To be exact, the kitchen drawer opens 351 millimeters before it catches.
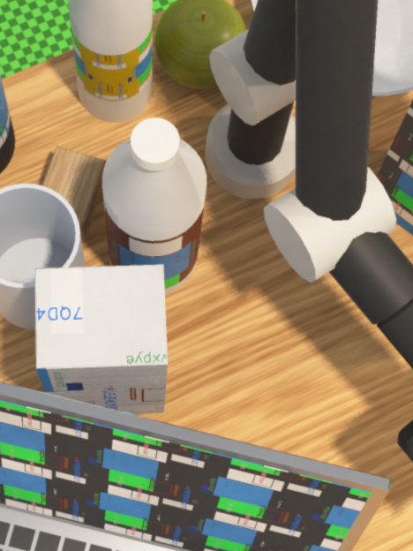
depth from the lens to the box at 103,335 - 779 millimeters.
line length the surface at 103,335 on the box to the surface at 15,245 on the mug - 206 millimeters.
